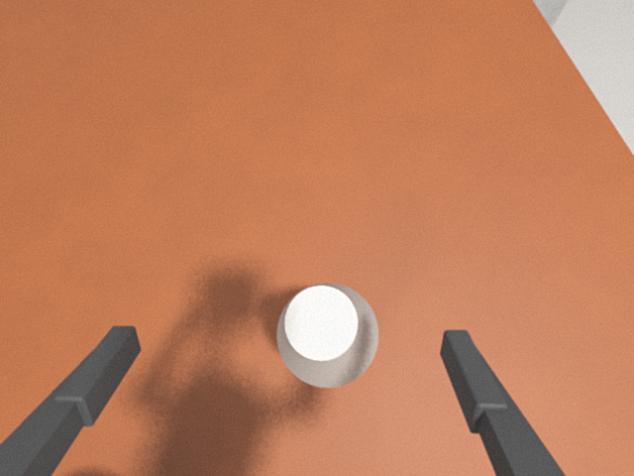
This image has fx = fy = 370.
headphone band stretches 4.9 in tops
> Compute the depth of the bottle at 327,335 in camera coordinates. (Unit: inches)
5.9 in.
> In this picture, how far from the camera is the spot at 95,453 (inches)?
11.3 in.
